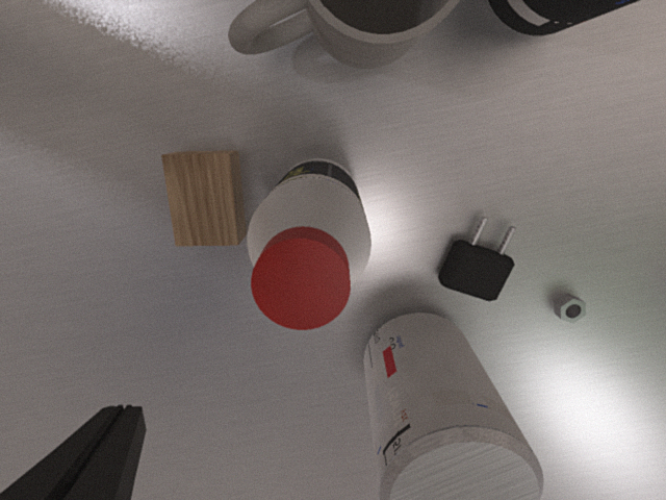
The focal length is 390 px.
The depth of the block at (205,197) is 21.9 cm.
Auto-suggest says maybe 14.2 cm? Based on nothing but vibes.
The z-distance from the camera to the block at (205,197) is 21.9 cm.
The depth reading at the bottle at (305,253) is 11.3 cm.
